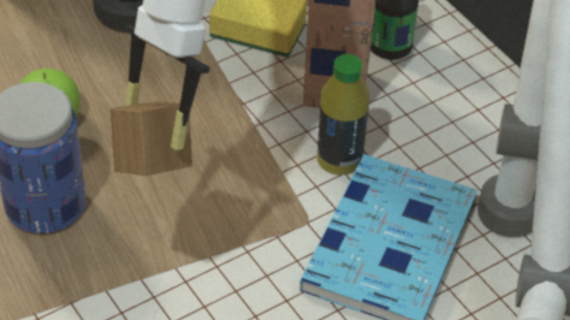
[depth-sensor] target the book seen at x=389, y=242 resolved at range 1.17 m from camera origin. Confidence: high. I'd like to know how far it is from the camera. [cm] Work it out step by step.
Depth ≈ 117.0 cm (your figure)
So the depth is 117.0 cm.
